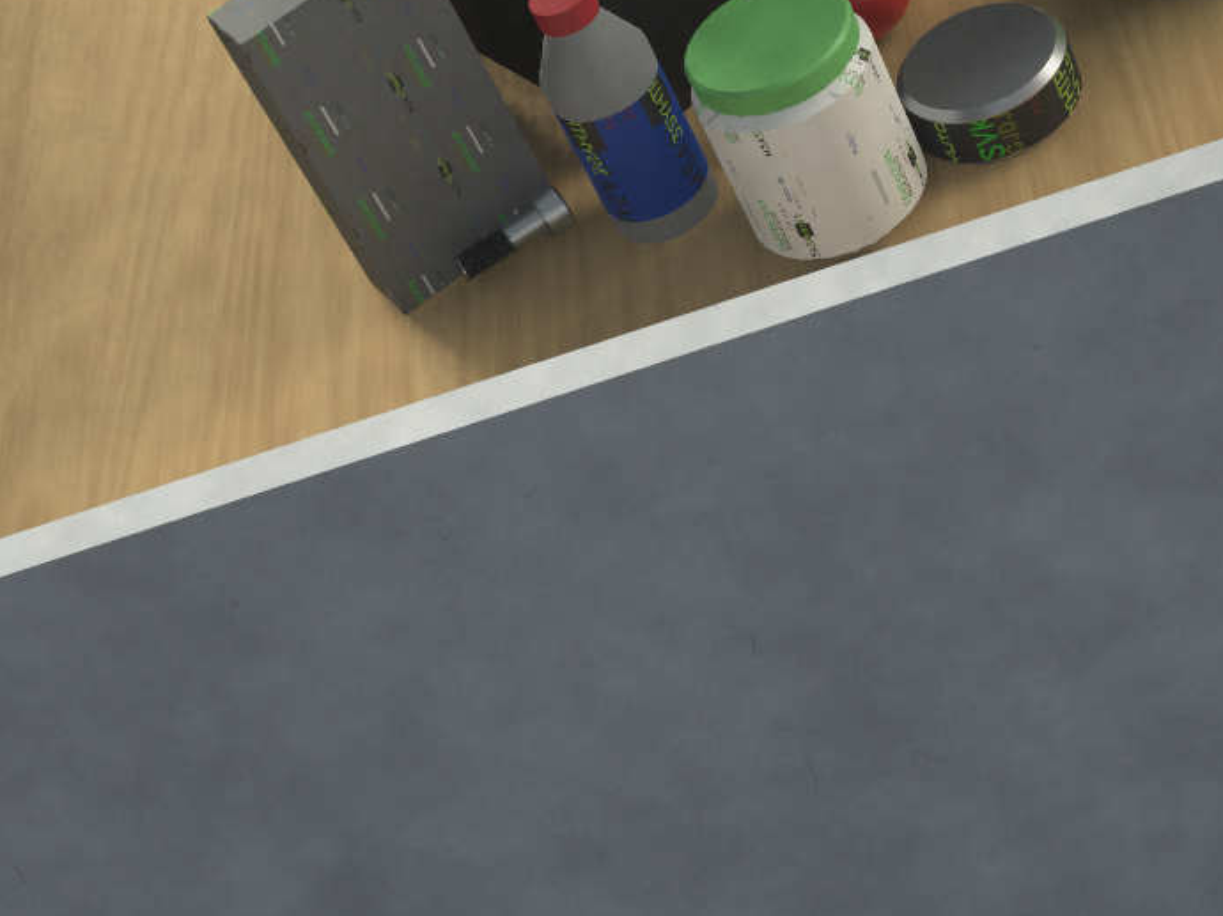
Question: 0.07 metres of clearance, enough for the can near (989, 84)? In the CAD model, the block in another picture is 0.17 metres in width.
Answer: No

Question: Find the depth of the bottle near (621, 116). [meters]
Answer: 1.4 metres

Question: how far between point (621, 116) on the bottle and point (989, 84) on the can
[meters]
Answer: 0.17 metres

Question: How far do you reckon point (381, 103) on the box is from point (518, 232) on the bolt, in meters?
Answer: 0.1 metres

